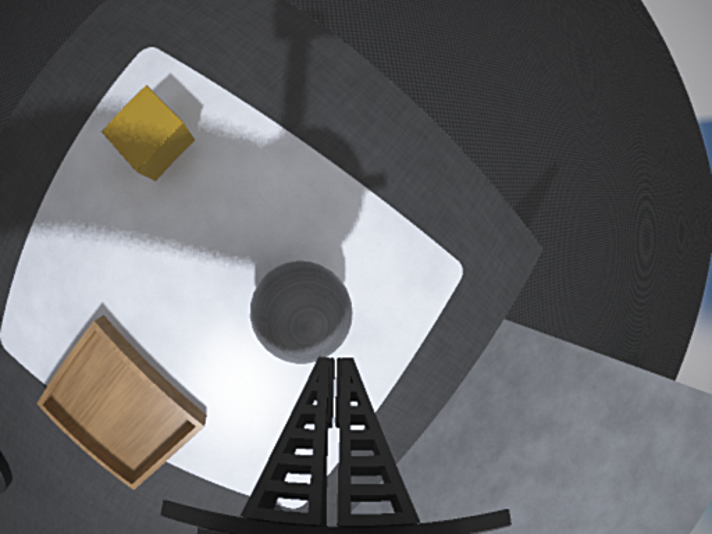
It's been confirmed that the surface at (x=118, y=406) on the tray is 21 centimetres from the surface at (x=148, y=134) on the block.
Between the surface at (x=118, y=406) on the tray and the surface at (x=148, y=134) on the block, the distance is 21 centimetres.
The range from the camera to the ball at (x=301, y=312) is 17 centimetres.
